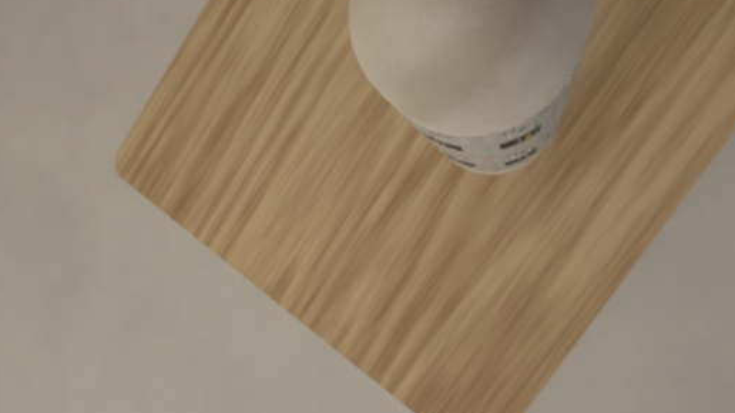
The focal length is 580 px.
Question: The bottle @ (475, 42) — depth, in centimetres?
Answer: The bottle @ (475, 42) sits about 12.2 cm away.

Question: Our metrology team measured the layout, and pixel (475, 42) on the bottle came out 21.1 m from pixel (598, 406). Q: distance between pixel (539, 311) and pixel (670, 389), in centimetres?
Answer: My estimate is 6.5 cm.

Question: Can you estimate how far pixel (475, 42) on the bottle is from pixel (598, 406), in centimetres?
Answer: That 21.1 m doesn't fit this picture. I'd estimate 21.1 cm.

